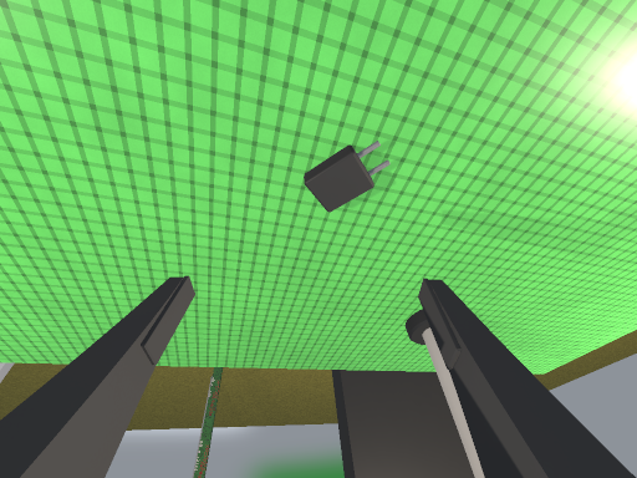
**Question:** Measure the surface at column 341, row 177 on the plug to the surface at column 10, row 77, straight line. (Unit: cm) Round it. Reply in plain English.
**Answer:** Straight-line distance, the surface at column 341, row 177 on the plug to the surface at column 10, row 77: 21 centimeters.

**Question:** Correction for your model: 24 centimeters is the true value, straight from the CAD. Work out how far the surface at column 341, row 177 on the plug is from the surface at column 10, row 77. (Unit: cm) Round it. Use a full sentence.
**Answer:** A string stretched from the surface at column 341, row 177 on the plug to the surface at column 10, row 77 would measure 24 centimeters.

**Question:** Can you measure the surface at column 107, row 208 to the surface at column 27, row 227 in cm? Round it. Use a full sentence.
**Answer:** The segment joining the surface at column 107, row 208 and the surface at column 27, row 227 has a length of 9 centimeters.

